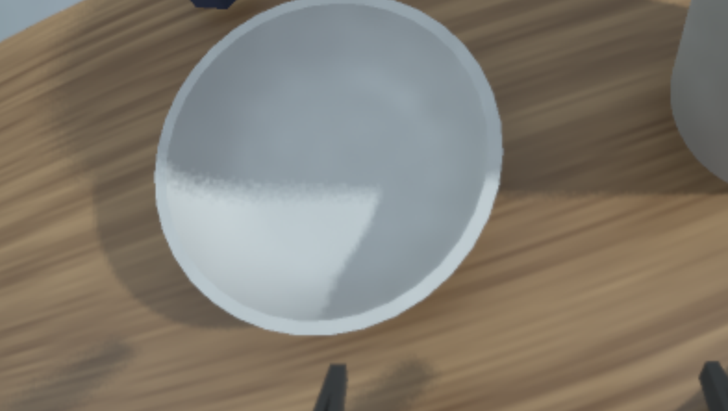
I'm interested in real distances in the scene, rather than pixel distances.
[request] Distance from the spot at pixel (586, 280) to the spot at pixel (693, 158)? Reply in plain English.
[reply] I get 4.1 cm.
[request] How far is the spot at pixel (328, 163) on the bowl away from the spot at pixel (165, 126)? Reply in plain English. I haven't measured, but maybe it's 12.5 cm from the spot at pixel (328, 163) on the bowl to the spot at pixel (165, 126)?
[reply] Estimated: 4.1 cm.
